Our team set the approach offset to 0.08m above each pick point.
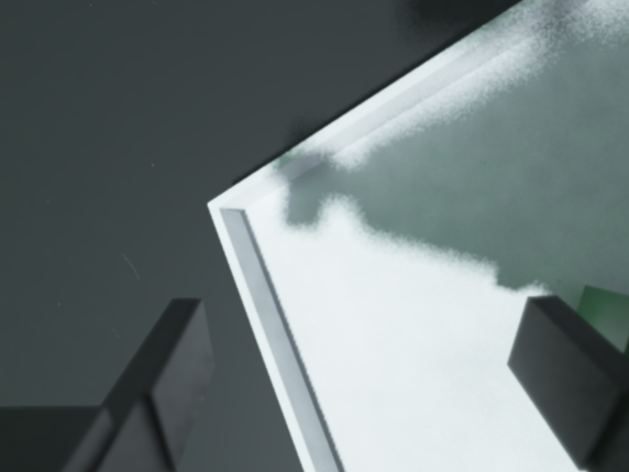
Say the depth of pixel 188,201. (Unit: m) about 0.162m
